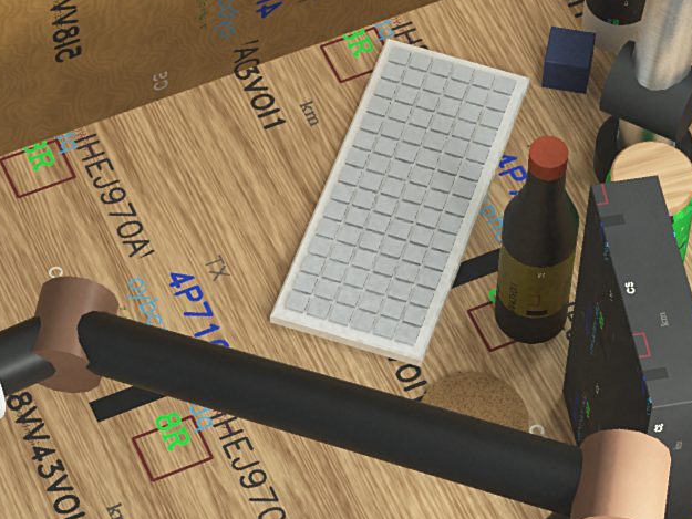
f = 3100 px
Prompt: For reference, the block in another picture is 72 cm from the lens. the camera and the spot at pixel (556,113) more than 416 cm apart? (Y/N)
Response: N

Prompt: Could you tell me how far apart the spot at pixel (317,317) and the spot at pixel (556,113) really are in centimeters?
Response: Approx. 30 cm

